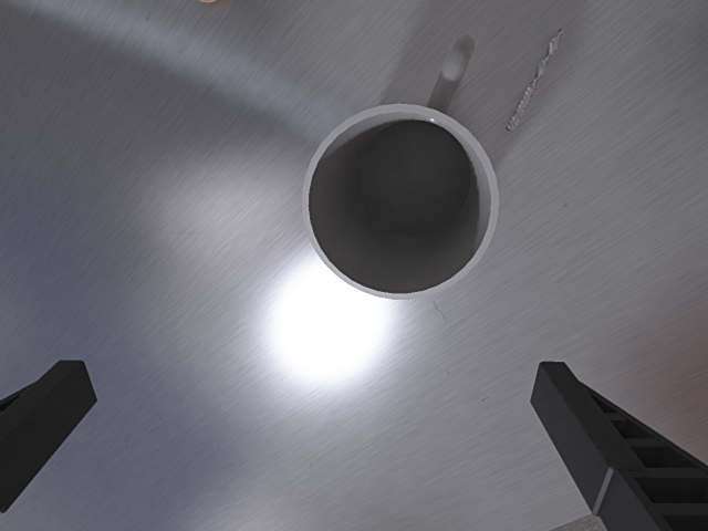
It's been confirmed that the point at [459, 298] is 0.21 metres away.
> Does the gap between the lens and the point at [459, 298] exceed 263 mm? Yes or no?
no
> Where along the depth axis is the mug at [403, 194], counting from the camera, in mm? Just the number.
196
